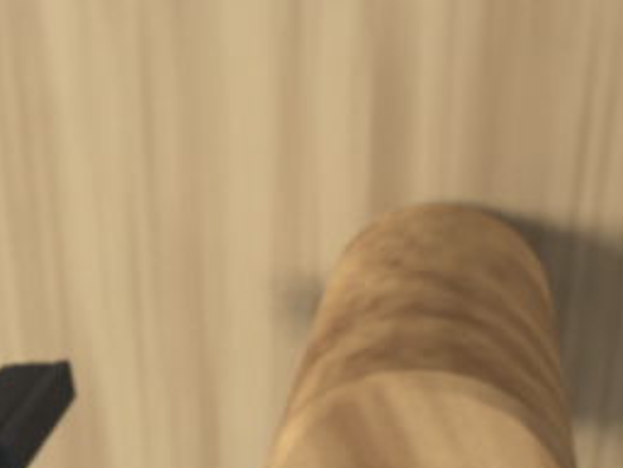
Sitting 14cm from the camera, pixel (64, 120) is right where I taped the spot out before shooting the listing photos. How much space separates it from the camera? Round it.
14cm
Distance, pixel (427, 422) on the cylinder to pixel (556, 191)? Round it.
5cm
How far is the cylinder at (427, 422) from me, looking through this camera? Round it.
9cm
